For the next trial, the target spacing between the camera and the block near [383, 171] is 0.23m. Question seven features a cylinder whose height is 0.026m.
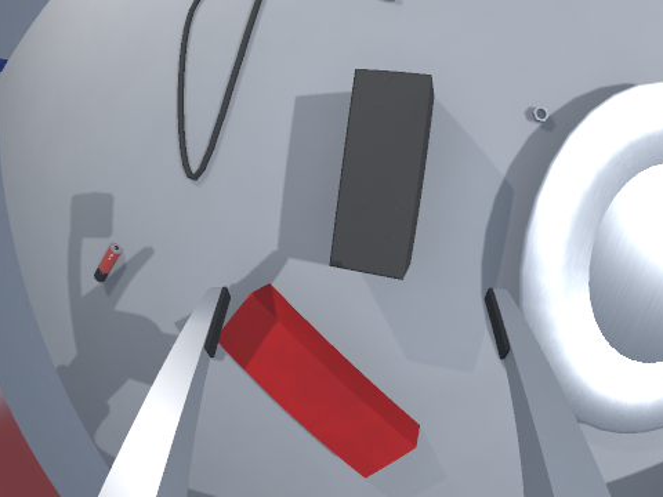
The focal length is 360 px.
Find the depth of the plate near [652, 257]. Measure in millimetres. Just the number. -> 180
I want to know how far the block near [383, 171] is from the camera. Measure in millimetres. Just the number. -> 188
